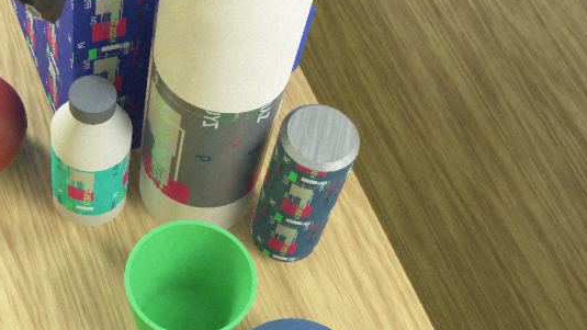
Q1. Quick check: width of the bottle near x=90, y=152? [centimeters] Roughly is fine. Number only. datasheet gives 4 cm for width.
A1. 4

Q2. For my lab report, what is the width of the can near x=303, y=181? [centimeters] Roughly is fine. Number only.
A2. 4

